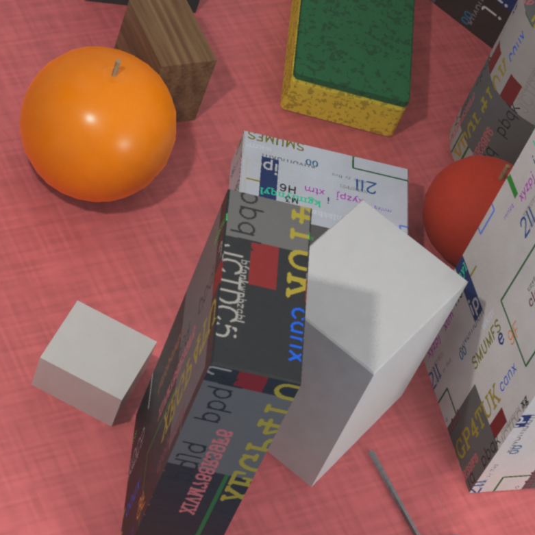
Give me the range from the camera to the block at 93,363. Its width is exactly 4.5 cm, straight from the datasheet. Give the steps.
True span ≈ 4.5 cm (given)
Edges: (50, 340), (136, 385)
Span in the image = sqrt((136 - 50)^2 + (385 - 340)^2) = 97 px
Focal length ≈ 1960 px
Distance from the camera = focal length * true span / span in the image = 1960 * 4.5 / 97 = 90.9 cm
